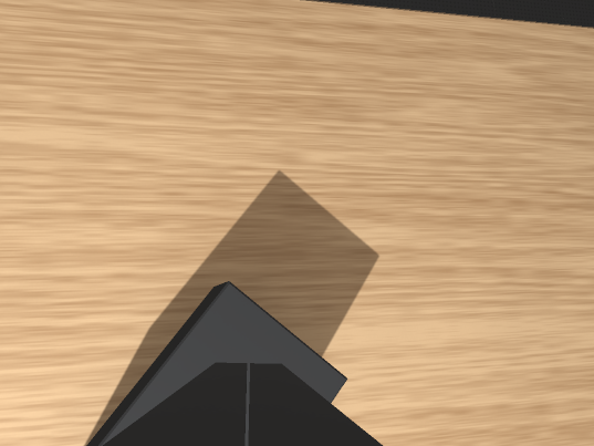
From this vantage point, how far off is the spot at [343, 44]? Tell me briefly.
28.1 cm, roughly.
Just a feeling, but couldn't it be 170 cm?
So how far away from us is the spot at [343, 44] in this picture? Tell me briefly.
It's 28.1 cm away.
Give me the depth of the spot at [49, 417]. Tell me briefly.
Looks like 21.4 cm.
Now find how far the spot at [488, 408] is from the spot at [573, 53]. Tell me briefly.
That's roughly 20.2 cm.
